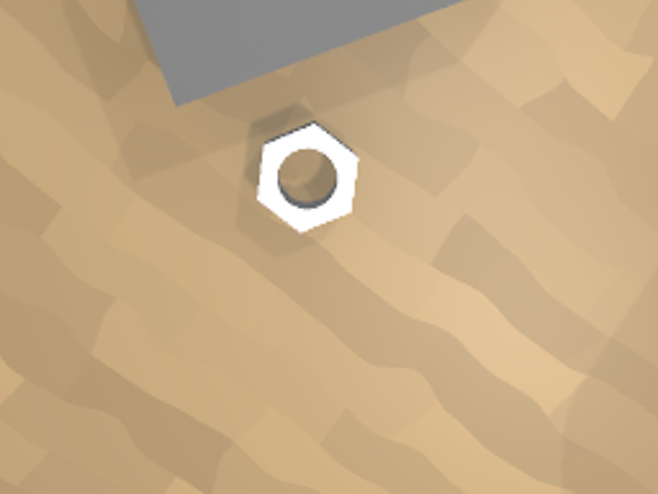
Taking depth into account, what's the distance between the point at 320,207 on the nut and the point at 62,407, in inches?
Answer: approximately 4 in
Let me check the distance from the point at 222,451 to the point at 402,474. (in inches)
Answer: approximately 2.2 in
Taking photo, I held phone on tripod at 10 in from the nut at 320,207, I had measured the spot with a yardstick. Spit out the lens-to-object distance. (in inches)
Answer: 10 in
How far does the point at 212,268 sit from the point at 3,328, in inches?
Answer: approximately 2.4 in
